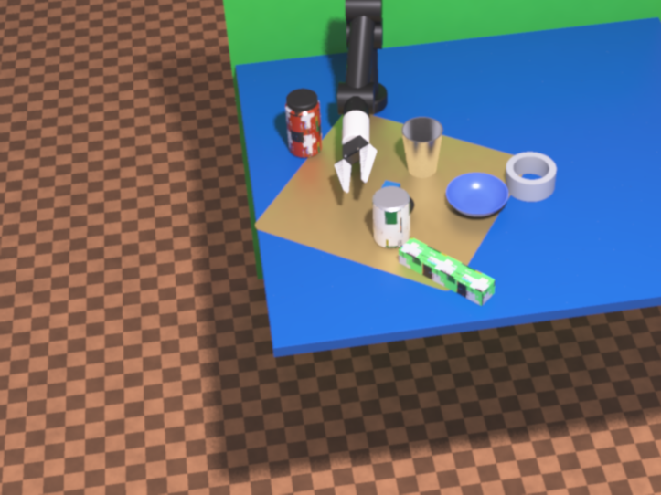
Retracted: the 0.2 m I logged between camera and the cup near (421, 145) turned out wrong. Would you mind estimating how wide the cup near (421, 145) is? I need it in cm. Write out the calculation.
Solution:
Distance ≈ 270.8 cm
Endpoints: (405, 150), (440, 144)
Size in pixels = sqrt((440 - 405)^2 + (150 - 144)^2) = 36 px
Focal length ≈ 1290 px
Real size = distance * size in pixels / focal length = 270.8 * 36 / 1290 = 7.6 cm
